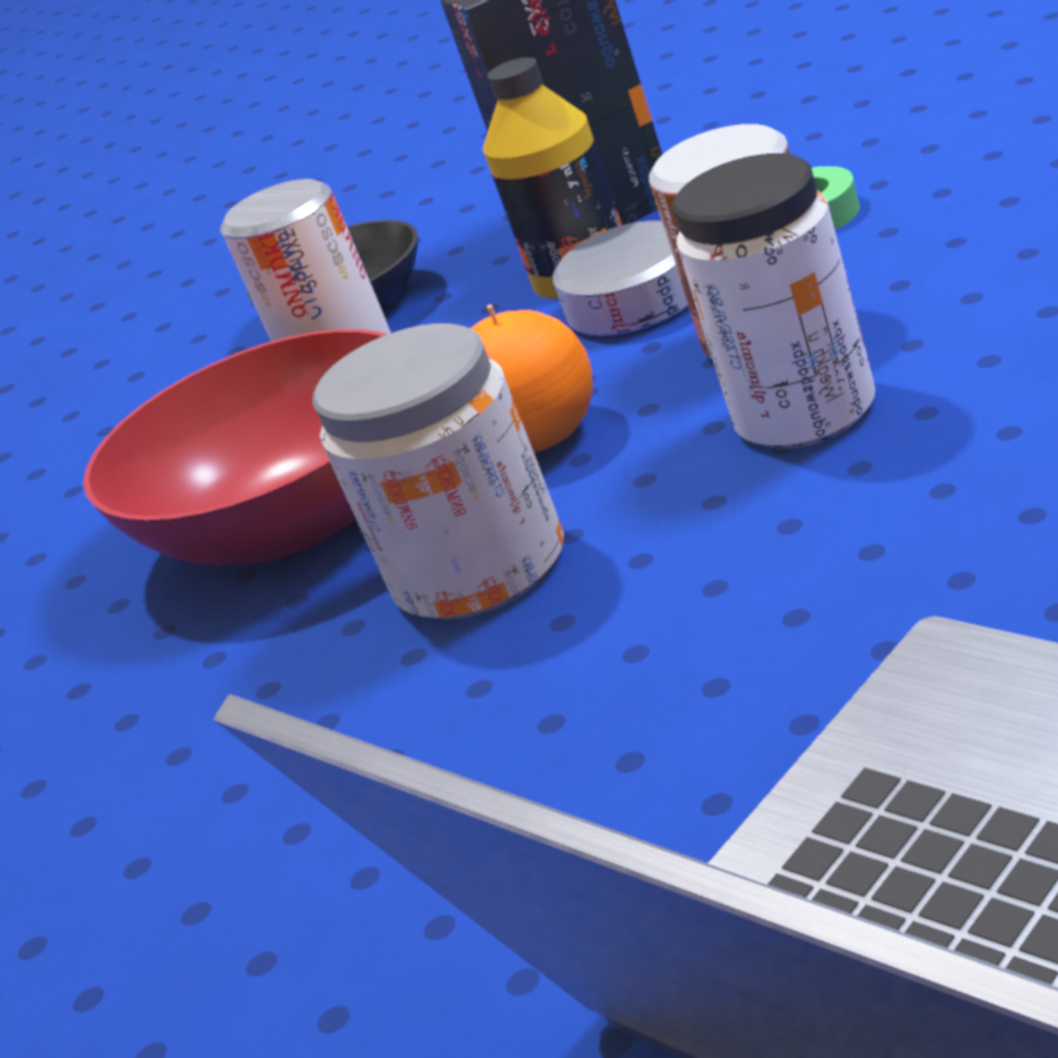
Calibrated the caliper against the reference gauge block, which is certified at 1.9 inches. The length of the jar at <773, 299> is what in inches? 5.5 inches
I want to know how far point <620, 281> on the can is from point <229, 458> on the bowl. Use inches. 9.4 inches
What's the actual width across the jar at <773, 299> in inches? 2.8 inches
